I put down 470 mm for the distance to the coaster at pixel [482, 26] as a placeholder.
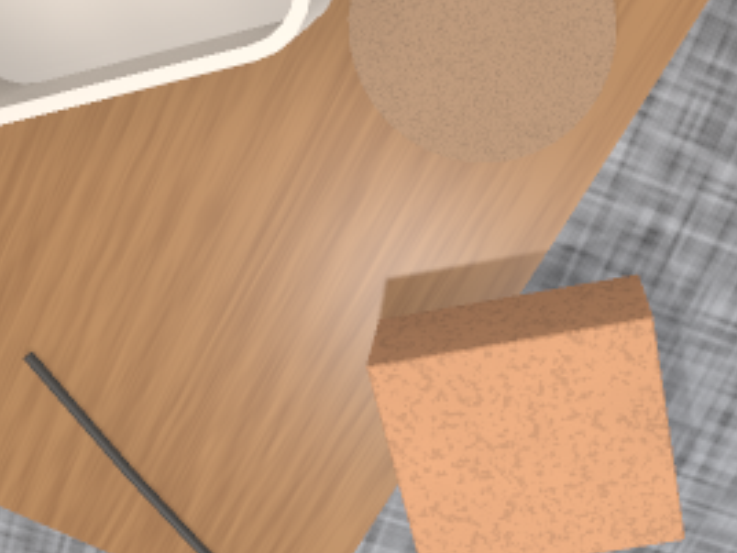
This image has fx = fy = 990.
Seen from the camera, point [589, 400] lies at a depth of 378 mm.
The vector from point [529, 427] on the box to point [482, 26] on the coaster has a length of 156 mm.
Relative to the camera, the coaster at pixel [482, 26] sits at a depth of 367 mm.
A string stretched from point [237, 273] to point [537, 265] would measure 125 mm.
